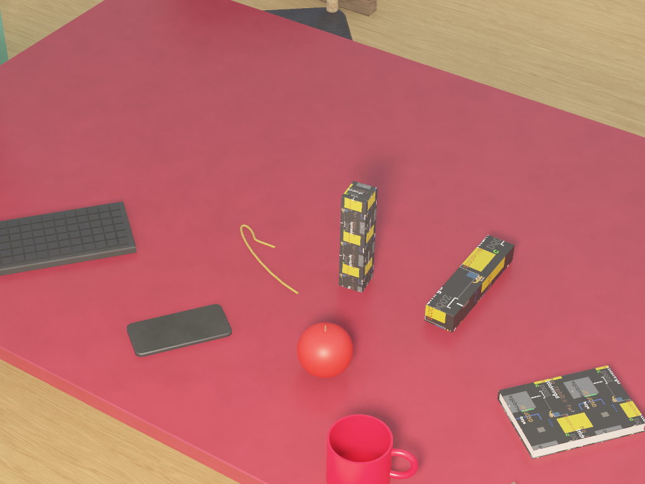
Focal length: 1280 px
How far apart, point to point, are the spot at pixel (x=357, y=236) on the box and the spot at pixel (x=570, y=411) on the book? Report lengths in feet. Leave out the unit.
1.4
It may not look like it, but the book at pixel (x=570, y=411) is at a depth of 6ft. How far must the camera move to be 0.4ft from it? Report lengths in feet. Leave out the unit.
5.6
